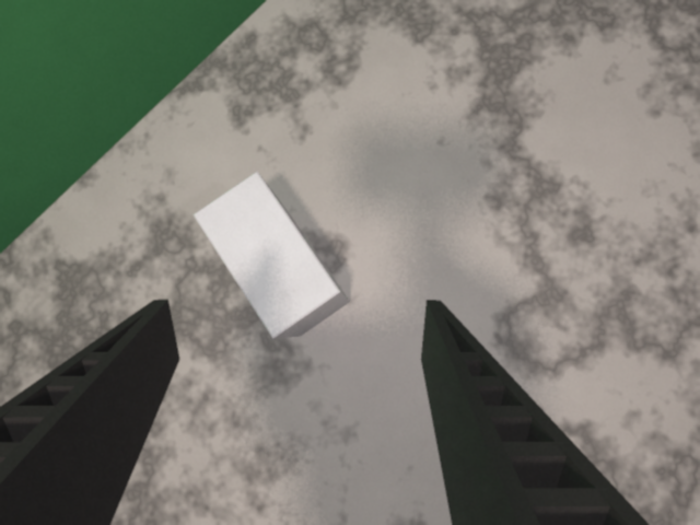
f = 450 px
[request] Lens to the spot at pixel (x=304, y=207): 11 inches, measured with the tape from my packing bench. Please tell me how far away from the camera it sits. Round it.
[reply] It's 11 inches away.
